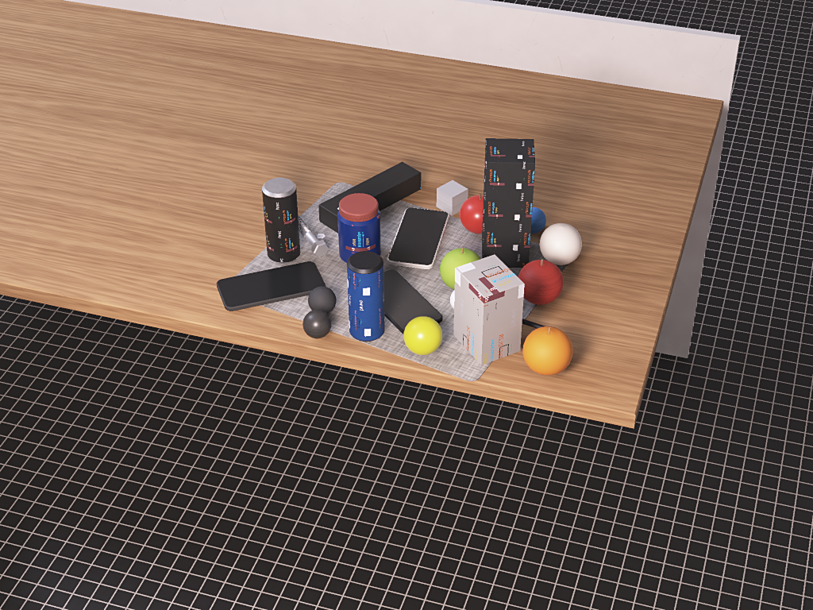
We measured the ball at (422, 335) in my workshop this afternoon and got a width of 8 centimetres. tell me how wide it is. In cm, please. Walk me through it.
Actual span = 8.0 cm (your figure)
No estimate is needed, so the answer is 8.0 cm.
